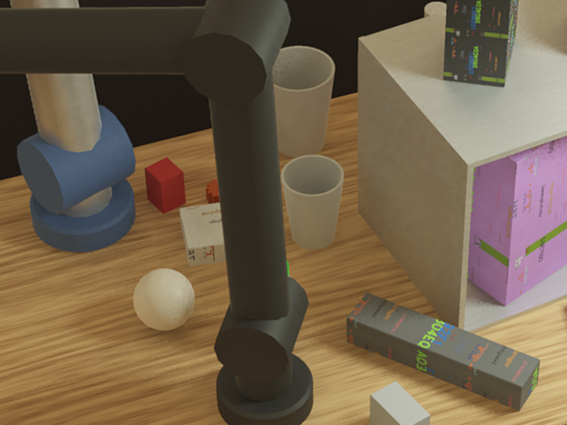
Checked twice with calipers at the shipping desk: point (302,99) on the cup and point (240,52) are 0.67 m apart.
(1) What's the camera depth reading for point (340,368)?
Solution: ~2.28 m
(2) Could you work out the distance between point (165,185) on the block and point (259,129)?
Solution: ~0.57 m
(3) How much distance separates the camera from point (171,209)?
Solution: ~2.5 m
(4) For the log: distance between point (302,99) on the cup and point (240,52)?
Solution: 0.67 m
